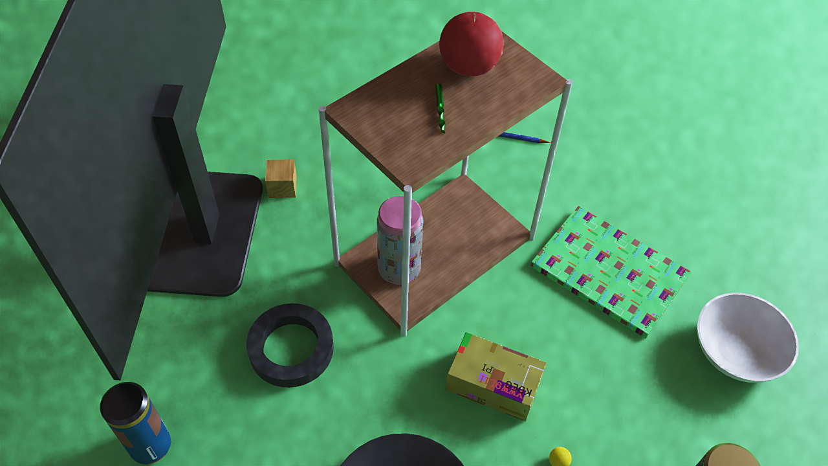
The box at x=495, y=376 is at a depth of 107.1 centimetres.
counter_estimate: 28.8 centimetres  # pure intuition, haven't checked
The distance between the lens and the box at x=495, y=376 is 107.1 centimetres.
